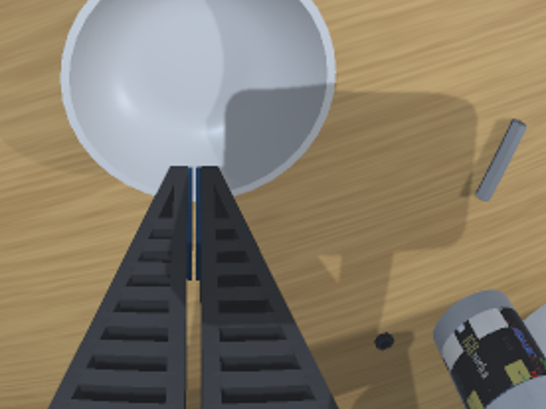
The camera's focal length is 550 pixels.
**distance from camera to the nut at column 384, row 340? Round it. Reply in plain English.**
I'd say 12 inches.

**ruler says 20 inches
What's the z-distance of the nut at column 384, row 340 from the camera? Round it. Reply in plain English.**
The camera is 20 inches from the nut at column 384, row 340.

